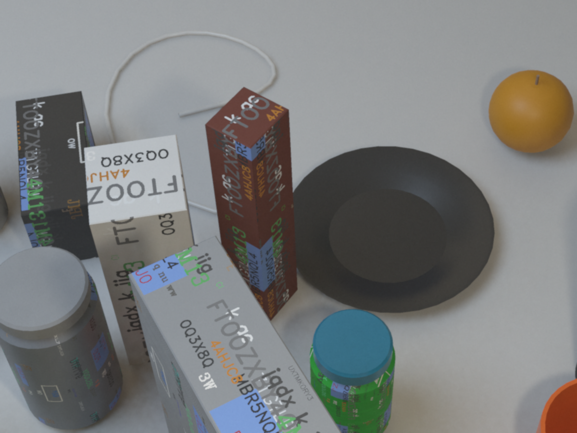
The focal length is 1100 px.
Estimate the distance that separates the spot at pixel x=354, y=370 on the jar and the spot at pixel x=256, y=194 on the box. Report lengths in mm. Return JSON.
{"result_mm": 139}
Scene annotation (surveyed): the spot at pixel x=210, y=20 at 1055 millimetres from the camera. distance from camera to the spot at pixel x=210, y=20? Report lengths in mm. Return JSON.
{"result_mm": 1055}
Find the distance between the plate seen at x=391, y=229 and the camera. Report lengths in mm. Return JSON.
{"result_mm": 889}
